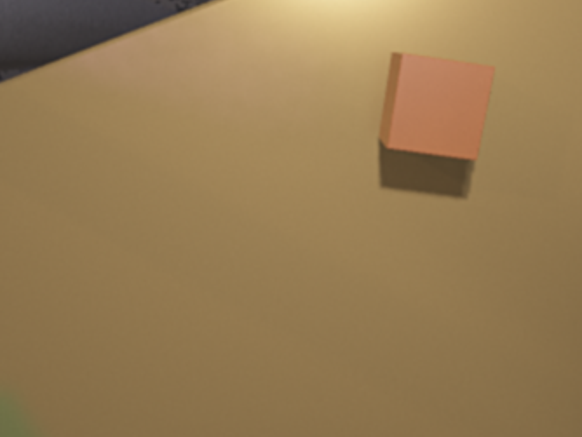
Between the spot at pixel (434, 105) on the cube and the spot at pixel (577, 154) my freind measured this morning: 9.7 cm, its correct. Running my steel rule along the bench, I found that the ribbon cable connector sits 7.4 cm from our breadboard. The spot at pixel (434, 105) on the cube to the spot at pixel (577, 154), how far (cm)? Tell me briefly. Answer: No need to estimate: it's 9.7 cm.
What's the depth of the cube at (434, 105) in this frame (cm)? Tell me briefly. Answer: Depth: 30.7 cm.
